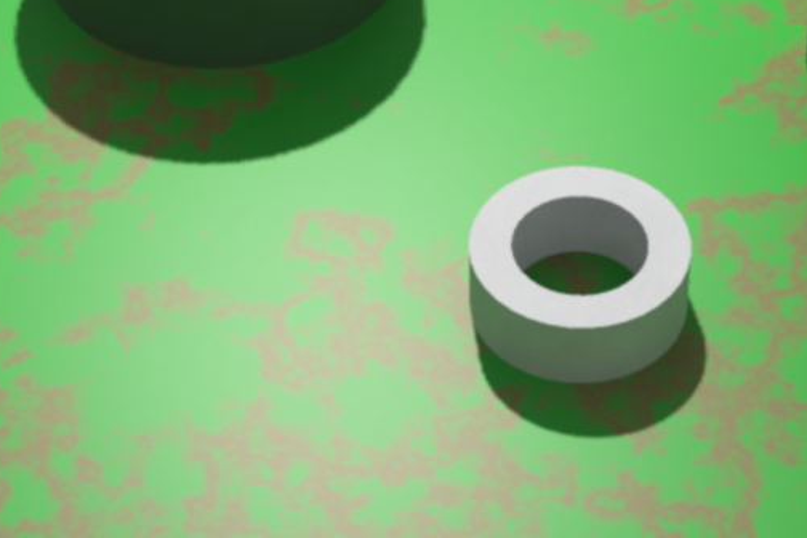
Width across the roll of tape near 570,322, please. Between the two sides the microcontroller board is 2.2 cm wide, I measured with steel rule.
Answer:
Roughly 5 cm
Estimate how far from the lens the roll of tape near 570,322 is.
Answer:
Roughly 67 cm
